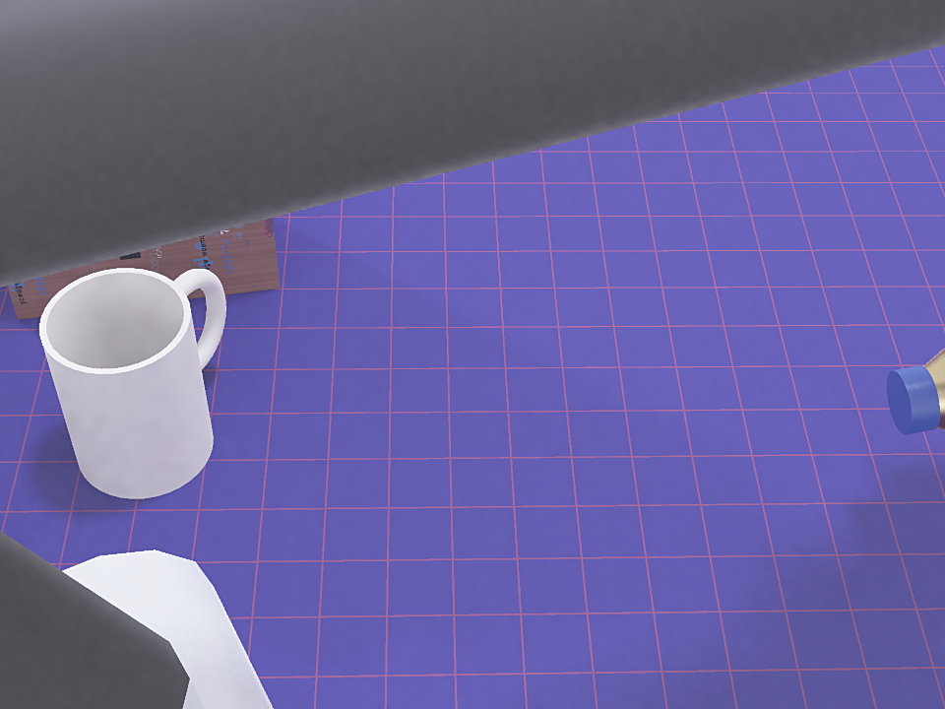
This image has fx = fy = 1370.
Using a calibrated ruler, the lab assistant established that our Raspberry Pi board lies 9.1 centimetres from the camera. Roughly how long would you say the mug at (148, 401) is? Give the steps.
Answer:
Depth: about 66.8 cm
Opposite edges: (130, 497), (133, 269)
Size in pixels = sqrt((133 - 130)^2 + (497 - 269)^2) = 228 px
Real size = depth * size in pixels / focal length = 66.8 * 228 / 1370 = 11.1 cm
